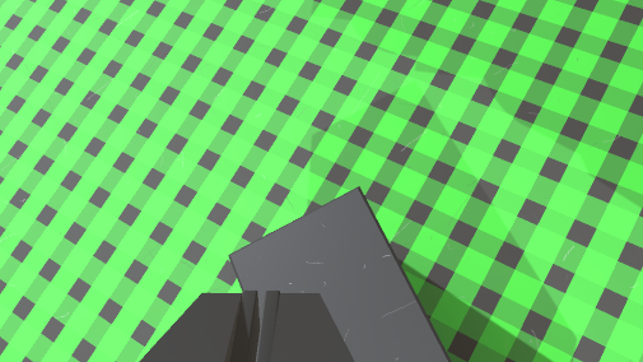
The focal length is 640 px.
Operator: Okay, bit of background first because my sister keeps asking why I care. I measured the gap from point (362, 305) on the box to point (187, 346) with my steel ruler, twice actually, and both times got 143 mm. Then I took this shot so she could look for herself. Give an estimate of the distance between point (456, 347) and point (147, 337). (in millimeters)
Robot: 178 mm
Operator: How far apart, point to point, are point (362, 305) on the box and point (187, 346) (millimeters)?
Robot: 143 mm
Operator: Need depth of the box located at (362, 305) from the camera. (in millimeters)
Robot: 239 mm
